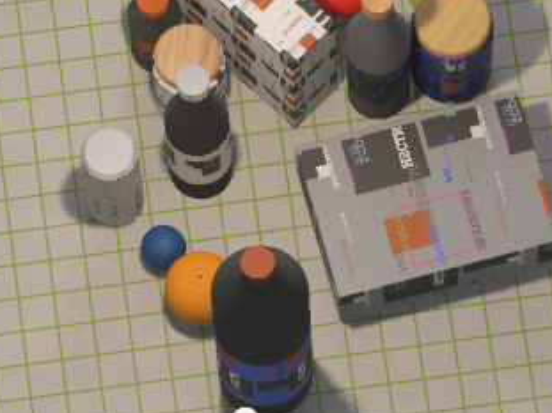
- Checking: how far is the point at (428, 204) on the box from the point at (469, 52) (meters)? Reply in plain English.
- Measured in 3D, the distance from the point at (428, 204) on the box to the point at (469, 52) is 0.15 m.
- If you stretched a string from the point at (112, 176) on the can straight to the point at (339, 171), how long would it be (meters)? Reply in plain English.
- The point at (112, 176) on the can and the point at (339, 171) are 0.22 m apart.
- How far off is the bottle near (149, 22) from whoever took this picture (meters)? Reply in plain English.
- The distance between the lens and the bottle near (149, 22) is 4.87 m.
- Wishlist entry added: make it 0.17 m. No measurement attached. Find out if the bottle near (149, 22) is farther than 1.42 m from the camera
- yes
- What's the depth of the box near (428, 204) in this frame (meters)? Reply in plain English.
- The box near (428, 204) is at a depth of 4.85 m.
